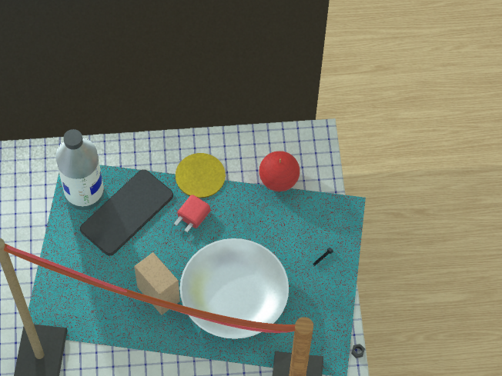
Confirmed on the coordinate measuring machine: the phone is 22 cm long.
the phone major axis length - 22 cm
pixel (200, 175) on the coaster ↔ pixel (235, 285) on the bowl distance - 30 cm
